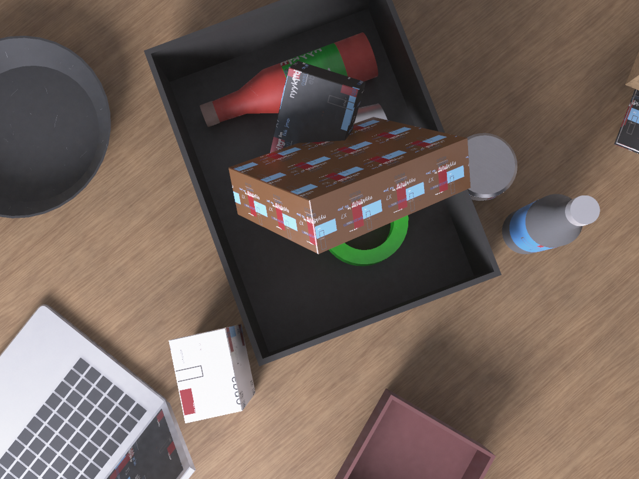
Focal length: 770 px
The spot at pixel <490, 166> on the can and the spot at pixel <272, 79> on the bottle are 299 millimetres apart.
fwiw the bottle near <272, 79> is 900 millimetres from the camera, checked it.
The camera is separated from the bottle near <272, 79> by 900 millimetres.
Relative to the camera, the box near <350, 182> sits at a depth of 705 millimetres.
